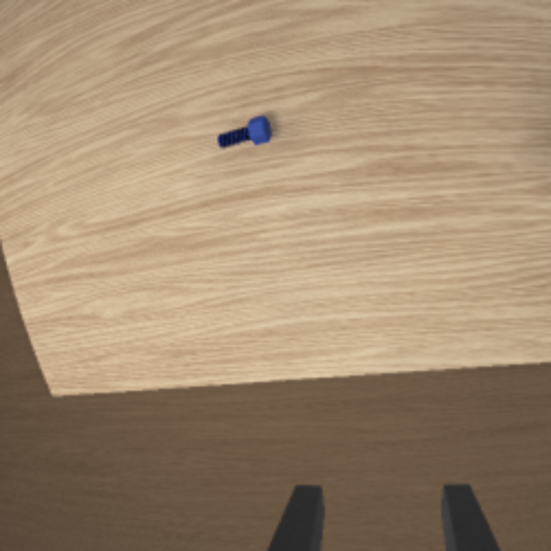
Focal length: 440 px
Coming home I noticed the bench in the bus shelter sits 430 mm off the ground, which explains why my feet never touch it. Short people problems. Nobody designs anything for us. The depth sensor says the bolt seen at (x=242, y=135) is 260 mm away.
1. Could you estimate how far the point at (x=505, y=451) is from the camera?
about 930 mm
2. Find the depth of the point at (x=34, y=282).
about 349 mm
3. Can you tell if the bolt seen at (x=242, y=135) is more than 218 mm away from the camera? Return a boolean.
true
